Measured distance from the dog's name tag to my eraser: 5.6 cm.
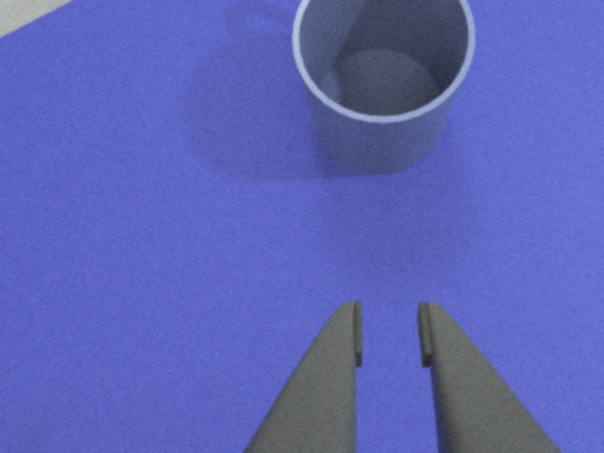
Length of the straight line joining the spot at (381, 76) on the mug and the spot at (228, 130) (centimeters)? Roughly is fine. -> 11
